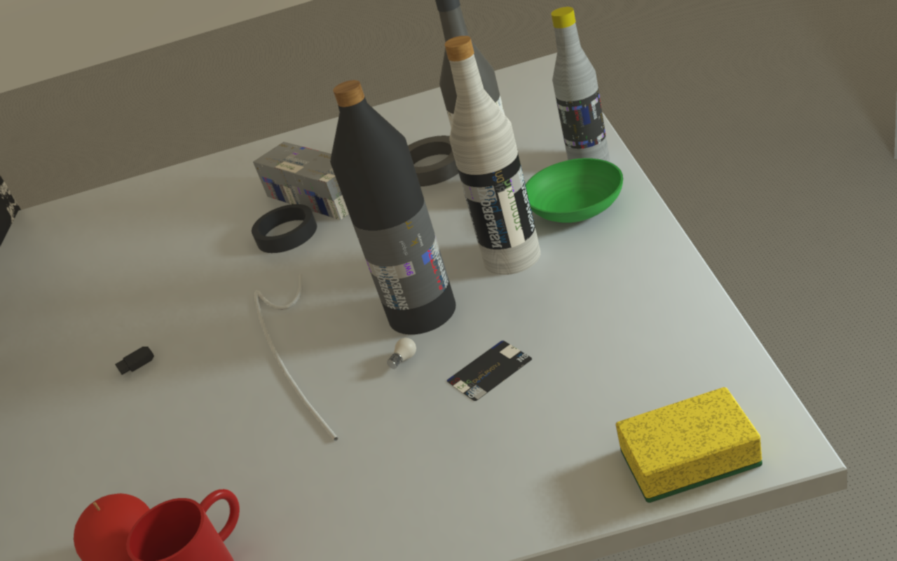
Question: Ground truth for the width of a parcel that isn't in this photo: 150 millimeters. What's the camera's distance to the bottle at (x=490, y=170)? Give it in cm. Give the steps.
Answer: Actual size ≈ 7.5 cm
Edge pixels: (455, 162), (517, 147)
Size in the image = √((517 - 455)² + (162 - 147)²) = 64 px
Focal length ≈ 920 px
Distance = focal length · actual size / size in the image = 920 · 7.5 / 64 = 107.8 cm
